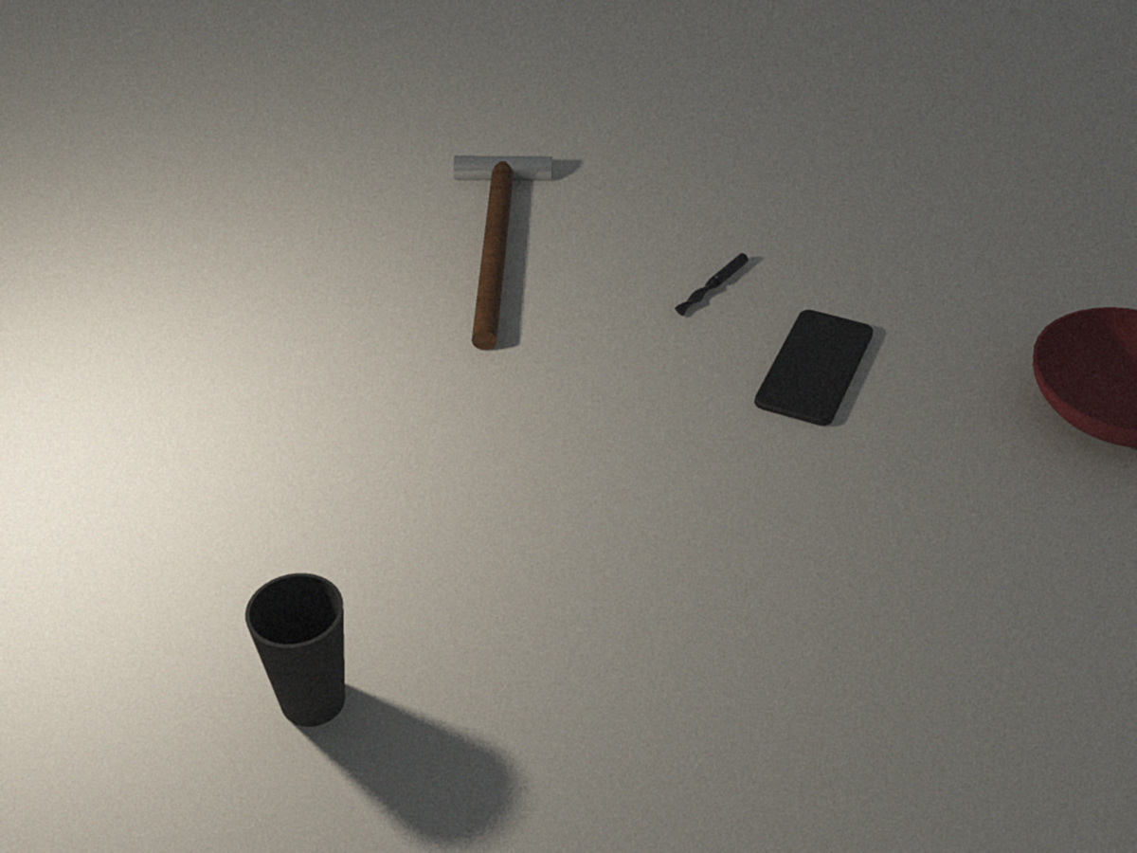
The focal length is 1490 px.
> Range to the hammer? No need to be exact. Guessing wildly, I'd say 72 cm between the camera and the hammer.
157 cm
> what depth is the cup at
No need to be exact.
107 cm
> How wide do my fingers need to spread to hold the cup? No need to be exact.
6 cm
